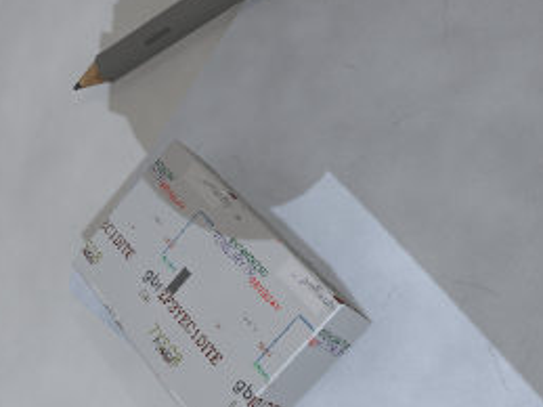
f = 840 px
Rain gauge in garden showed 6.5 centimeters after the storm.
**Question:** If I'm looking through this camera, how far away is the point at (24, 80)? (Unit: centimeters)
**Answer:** Roughly 44.1 cm.

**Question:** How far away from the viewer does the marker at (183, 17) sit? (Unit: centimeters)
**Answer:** Roughly 37.8 cm.

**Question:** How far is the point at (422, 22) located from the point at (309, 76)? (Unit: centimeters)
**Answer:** Roughly 4.7 cm.

